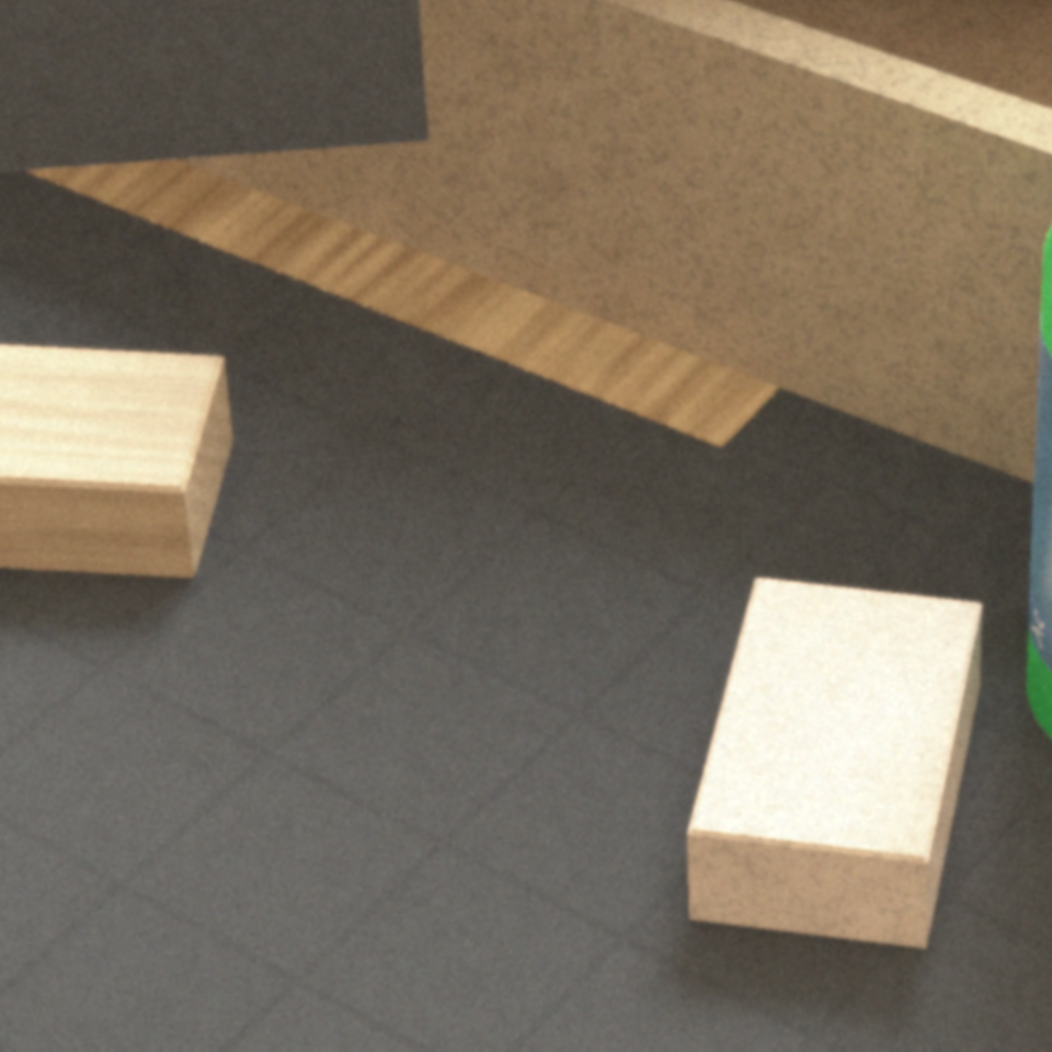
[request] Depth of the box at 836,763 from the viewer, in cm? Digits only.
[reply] 74.2
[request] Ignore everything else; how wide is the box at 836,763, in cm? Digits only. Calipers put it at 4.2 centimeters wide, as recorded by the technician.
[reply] 4.2
